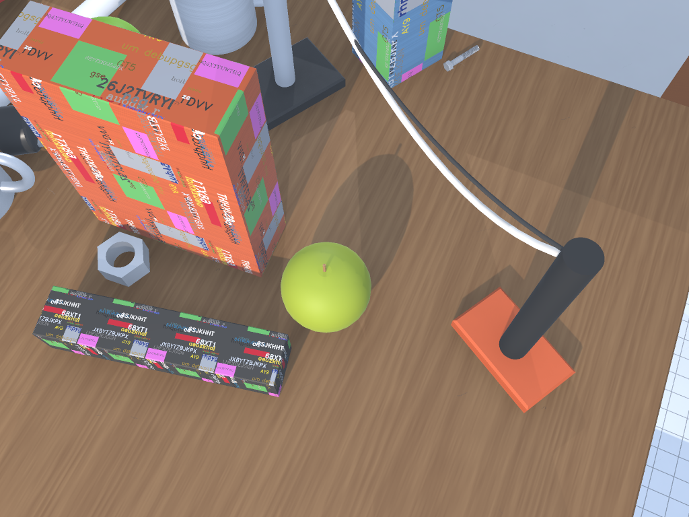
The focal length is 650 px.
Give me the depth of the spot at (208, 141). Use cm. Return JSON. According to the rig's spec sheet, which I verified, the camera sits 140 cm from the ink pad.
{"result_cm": 38.7}
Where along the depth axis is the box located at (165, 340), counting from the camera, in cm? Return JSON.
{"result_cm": 50.8}
